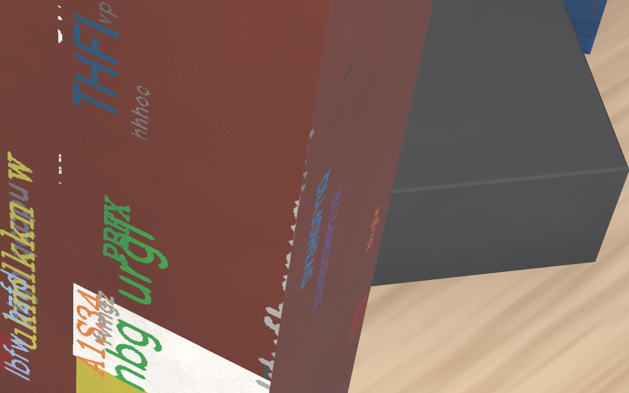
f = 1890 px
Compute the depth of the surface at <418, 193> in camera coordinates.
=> 21.9 inches
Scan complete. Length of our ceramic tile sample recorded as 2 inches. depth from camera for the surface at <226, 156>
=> 14 inches
